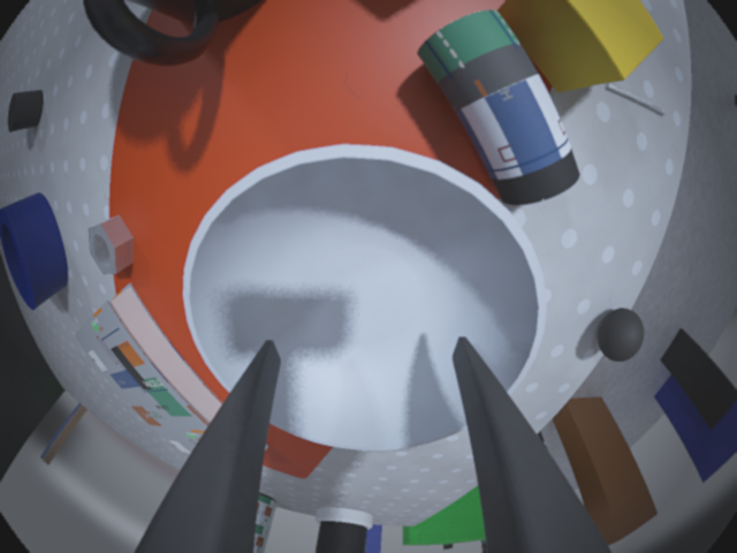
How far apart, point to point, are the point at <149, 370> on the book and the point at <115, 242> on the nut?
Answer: Roughly 92 mm in a straight line.
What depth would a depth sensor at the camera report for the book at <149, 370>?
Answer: 139 mm or so.
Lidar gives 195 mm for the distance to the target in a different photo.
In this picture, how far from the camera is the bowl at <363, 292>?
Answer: The bowl at <363, 292> sits about 121 mm away.
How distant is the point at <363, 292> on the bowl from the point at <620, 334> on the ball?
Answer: They're about 143 mm apart.
